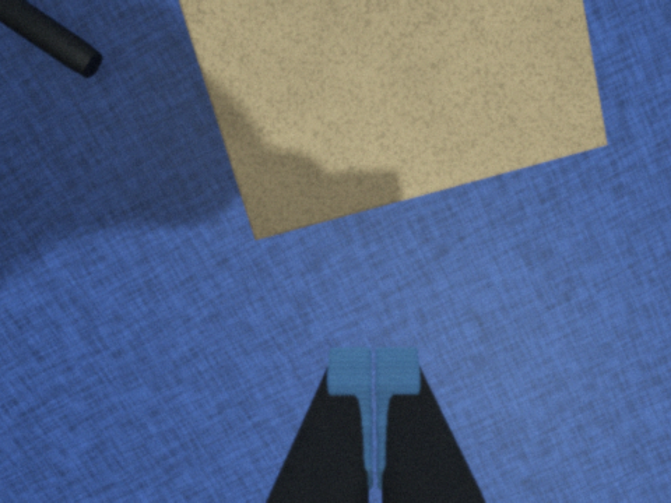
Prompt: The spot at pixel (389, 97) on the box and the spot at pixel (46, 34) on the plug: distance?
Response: About 13.3cm

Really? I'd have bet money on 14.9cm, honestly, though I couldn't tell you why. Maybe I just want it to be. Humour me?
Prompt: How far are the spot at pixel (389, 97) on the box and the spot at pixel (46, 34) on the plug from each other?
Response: About 13.3cm

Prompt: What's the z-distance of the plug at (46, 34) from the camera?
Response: About 19.2cm

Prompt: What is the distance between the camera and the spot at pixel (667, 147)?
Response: About 20.1cm

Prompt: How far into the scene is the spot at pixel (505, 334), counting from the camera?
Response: About 21.8cm

